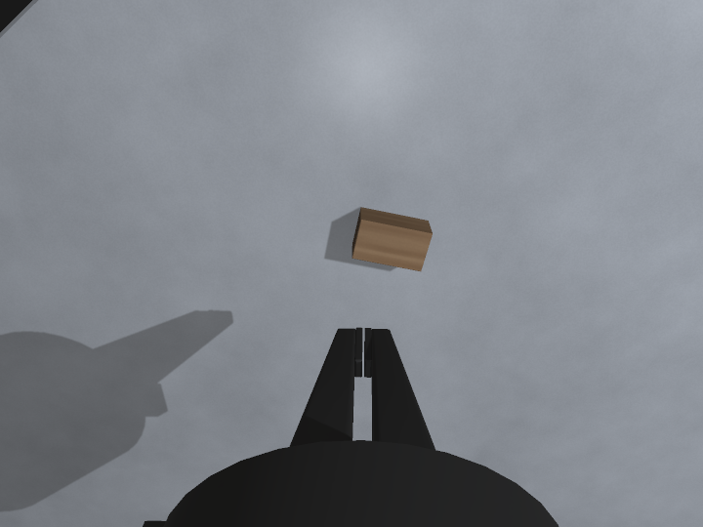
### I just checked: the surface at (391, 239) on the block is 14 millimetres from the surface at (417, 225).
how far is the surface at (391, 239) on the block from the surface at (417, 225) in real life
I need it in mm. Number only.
14

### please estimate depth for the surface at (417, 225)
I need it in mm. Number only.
216

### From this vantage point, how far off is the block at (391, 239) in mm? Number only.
213

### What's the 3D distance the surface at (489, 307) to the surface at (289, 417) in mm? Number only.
132

